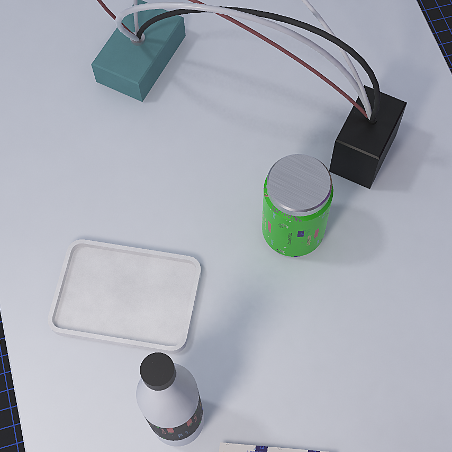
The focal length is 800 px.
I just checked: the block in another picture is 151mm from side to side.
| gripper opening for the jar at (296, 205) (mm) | 75 |
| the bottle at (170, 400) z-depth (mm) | 737 |
